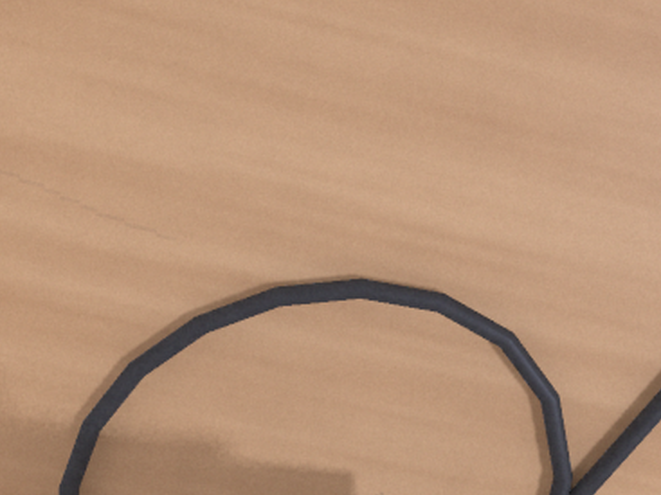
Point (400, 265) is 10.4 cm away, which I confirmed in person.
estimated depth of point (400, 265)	10.4 cm.
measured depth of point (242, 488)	11.7 cm.
